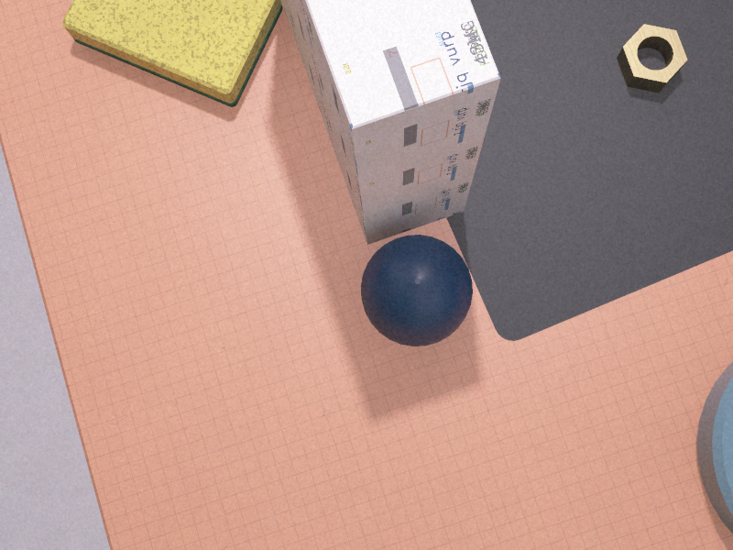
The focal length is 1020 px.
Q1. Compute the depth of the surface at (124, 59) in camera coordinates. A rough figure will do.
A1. 0.6 m.

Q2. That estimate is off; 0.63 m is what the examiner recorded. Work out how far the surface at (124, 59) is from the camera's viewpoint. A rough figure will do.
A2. 0.63 m.

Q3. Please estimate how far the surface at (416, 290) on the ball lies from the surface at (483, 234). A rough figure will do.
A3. 0.09 m.

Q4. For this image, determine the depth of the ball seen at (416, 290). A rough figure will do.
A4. 0.55 m.

